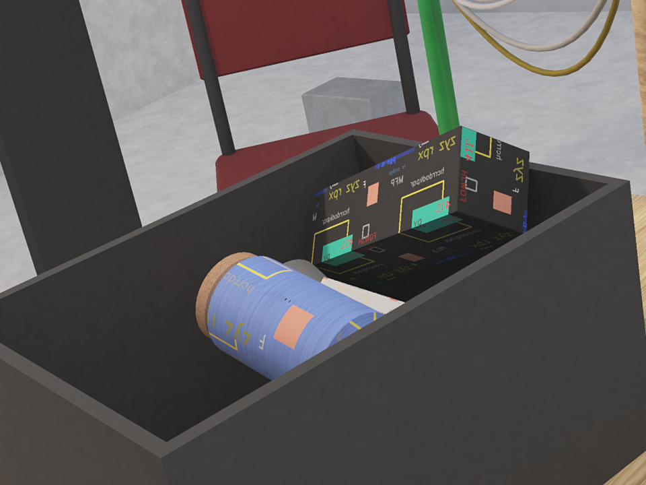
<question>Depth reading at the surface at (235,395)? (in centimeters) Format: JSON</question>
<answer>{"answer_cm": 102.9}</answer>
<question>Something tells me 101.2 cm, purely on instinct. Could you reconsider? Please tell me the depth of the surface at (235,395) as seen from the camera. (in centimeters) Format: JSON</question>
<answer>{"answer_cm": 102.9}</answer>
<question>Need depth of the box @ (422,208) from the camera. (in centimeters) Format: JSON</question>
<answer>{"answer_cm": 88.4}</answer>
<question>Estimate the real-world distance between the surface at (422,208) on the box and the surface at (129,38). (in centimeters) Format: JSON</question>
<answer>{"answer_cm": 381}</answer>
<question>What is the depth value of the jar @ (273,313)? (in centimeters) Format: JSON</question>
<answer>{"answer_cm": 81.6}</answer>
